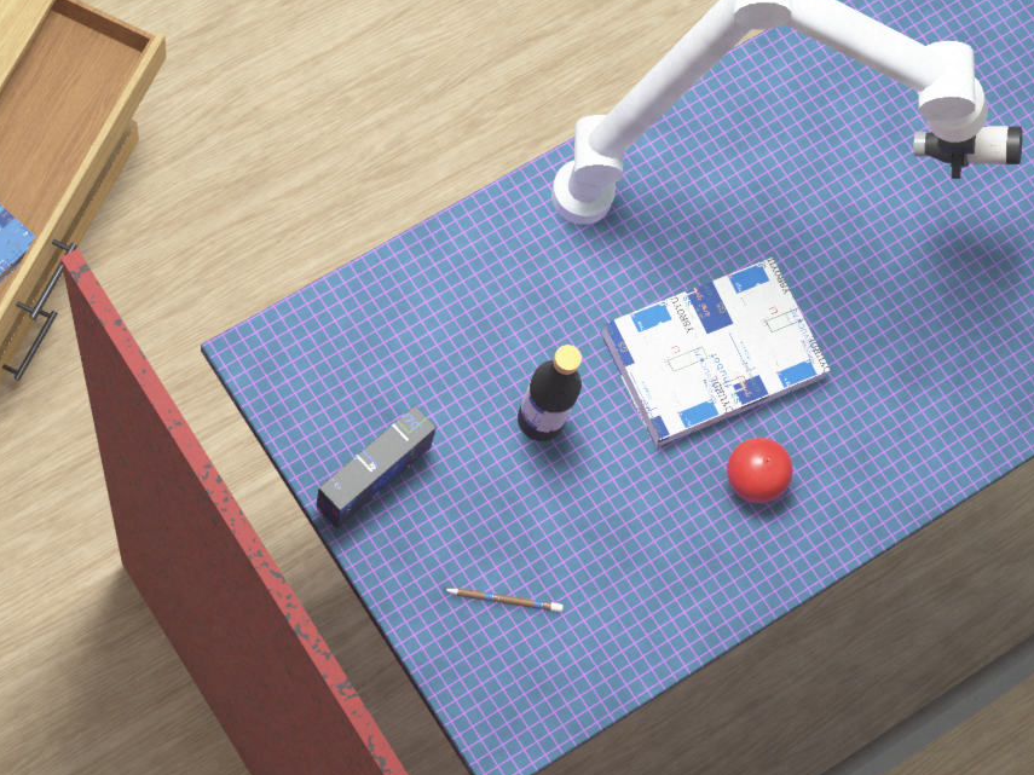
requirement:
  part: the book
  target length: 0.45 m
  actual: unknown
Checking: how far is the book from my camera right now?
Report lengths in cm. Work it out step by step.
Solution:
True size: about 24.6 cm
Opposite edges: (627, 386), (800, 315)
Size in the image = sqrt((800 - 627)^2 + (386 - 315)^2) = 187 px
Focal length: about 2170 px
Distance = focal length * true size / size in the image = 2170 * 24.6 / 187 = 285.5 cm
